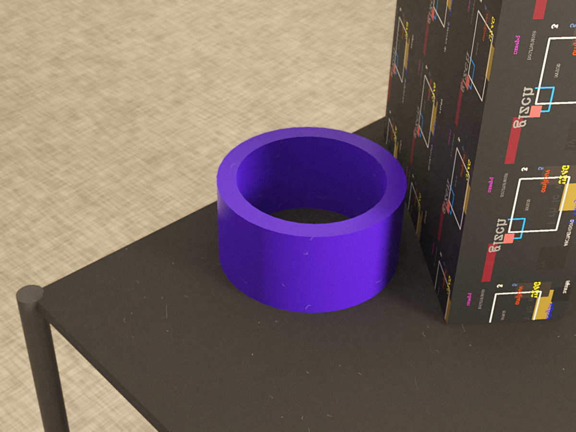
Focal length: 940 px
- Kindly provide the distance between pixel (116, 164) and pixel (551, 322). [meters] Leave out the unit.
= 0.74
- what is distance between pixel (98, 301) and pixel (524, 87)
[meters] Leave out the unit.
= 0.23
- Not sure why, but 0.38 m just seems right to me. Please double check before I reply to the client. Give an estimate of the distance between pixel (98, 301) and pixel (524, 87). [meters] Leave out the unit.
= 0.23
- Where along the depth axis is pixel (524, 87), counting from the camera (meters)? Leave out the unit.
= 0.38
